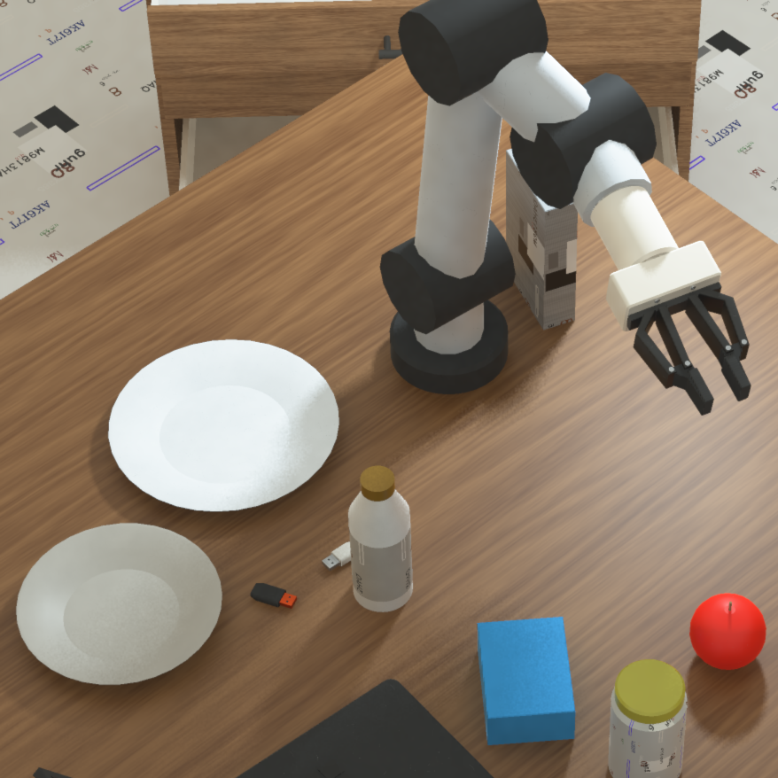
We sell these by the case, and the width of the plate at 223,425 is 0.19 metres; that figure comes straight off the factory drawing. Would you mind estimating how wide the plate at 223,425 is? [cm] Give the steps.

Actual size ≈ 19.0 cm (as stated)
Answer: 19.0 cm
